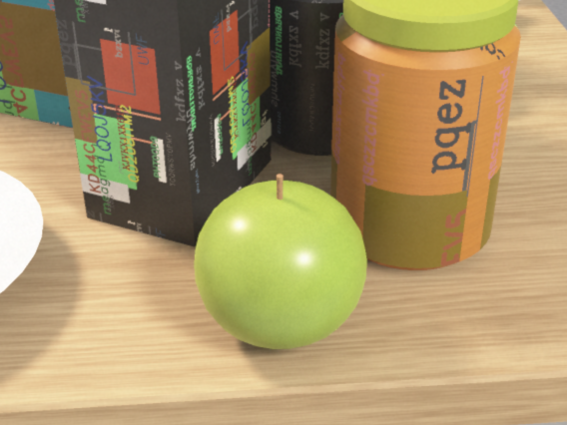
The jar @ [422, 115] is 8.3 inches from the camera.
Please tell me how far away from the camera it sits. 8.3 inches
